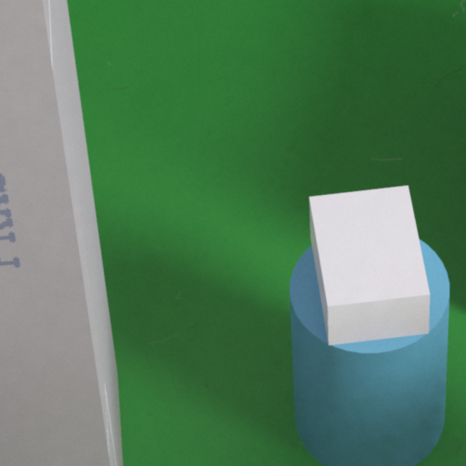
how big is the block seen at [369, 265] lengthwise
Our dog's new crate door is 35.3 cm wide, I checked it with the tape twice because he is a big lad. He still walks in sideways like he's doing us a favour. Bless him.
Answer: 2.9 cm.
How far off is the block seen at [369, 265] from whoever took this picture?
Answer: 48.6 cm.
